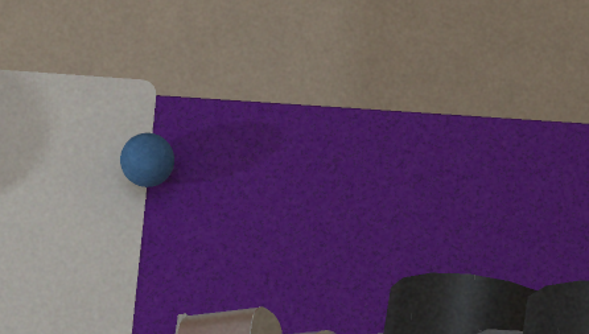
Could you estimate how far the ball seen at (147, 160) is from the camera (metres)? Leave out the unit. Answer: 1.2
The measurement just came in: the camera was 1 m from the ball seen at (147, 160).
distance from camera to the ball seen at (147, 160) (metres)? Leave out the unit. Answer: 1
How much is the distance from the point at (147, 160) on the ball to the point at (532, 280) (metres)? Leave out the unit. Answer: 0.24
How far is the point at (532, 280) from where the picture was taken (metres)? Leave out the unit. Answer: 1.01
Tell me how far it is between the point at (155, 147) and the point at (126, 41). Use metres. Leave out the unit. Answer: 0.89
